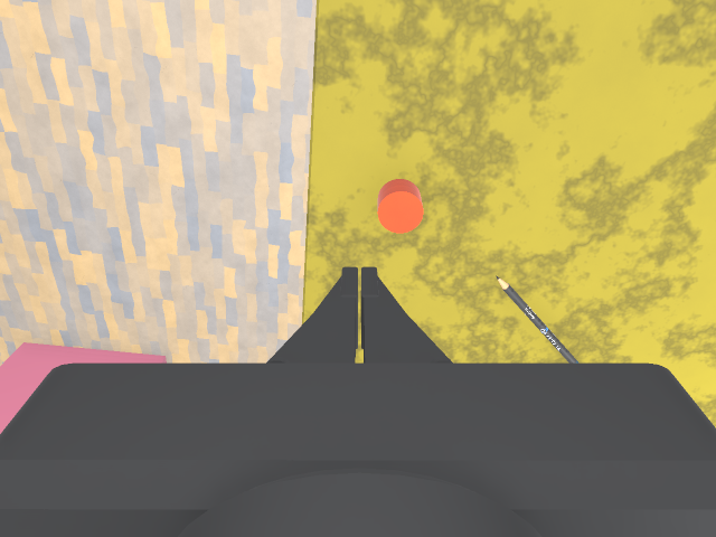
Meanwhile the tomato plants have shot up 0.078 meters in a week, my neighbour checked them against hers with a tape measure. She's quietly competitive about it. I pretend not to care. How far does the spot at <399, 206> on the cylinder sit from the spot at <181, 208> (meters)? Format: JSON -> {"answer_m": 1.102}
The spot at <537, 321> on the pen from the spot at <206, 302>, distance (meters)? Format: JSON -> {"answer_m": 1.226}
